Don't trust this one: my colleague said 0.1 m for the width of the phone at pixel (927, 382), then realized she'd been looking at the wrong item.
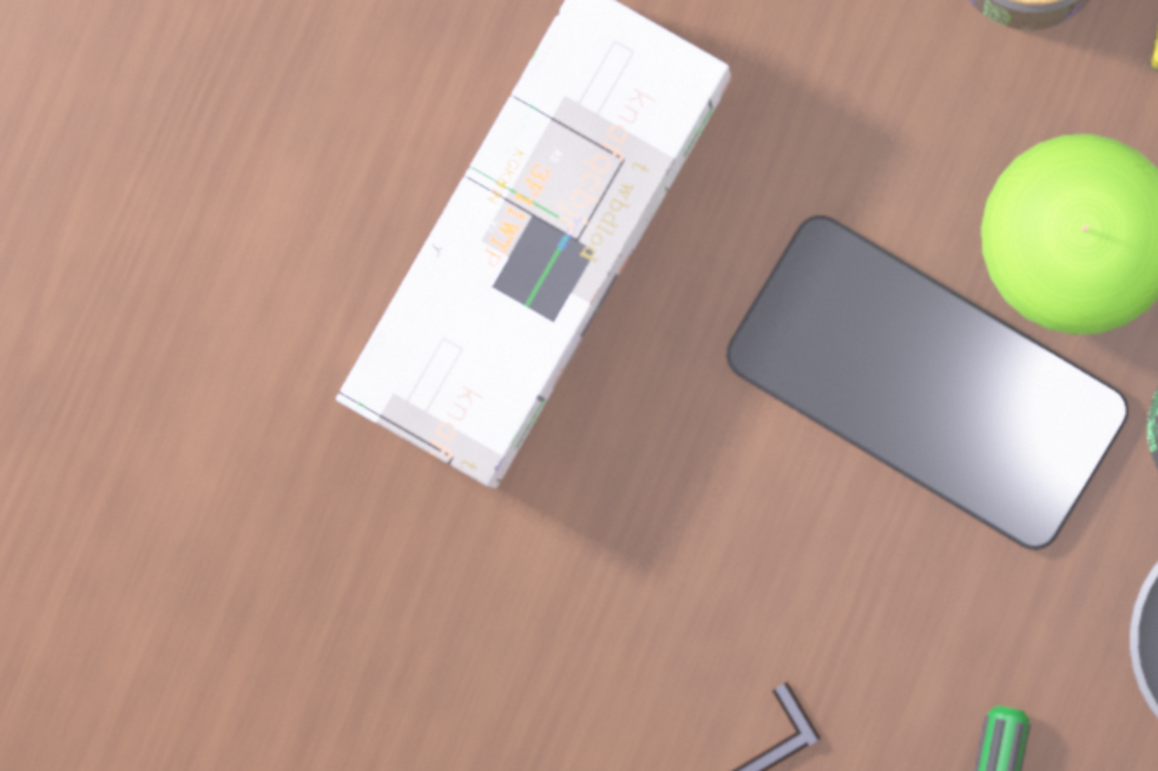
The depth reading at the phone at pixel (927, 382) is 2.57 m.
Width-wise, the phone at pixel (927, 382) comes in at 0.08 m.
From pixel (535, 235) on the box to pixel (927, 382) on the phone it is 0.18 m.
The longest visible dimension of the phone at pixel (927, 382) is 0.16 m.
